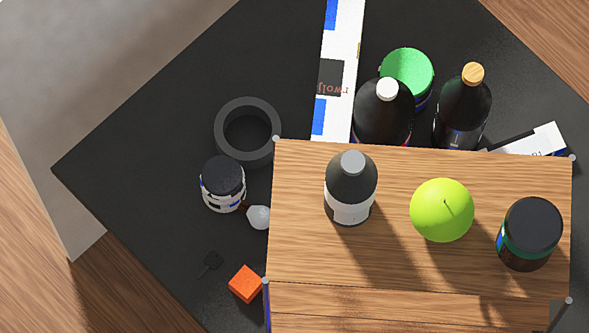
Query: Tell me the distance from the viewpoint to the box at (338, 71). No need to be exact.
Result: approx. 2.6 meters
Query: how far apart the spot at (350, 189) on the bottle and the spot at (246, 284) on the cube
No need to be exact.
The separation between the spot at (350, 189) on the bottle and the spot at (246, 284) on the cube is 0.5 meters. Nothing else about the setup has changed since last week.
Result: 0.5 meters
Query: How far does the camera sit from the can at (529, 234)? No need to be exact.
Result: approx. 2.1 meters
